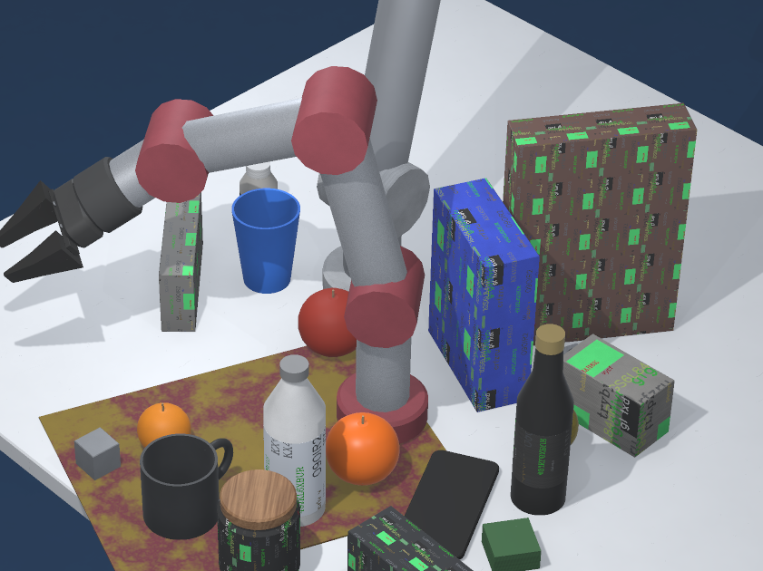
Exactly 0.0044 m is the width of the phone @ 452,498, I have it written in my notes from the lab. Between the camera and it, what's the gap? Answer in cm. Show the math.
0.0044 m can't be right, so I'll go by the picture.
True span ≈ 7.7 cm
Edge pixels: (417, 486), (481, 512)
Span in pixels = √((481 − 417)² + (512 − 486)²) = 69 px
Focal length ≈ 2510 px
Distance from the camera = focal length × true span / span in pixels = 2510 × 7.7 / 69 = 280.1 cm
